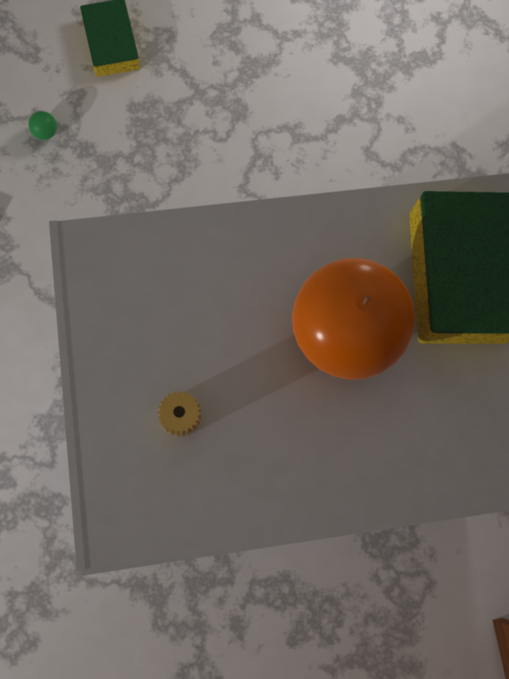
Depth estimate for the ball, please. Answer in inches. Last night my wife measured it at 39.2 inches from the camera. 39.2 inches
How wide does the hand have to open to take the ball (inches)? roughly 1.5 inches
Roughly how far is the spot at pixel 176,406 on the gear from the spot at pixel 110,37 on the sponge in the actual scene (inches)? roughly 30.4 inches
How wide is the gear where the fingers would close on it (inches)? roughly 1.1 inches
